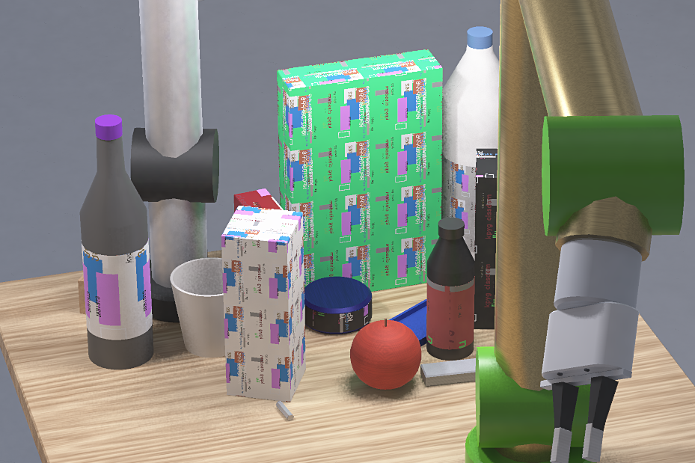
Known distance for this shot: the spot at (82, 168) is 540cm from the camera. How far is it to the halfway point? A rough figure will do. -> 270cm.
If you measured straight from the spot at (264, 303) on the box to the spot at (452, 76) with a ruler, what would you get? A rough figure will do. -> About 40cm.
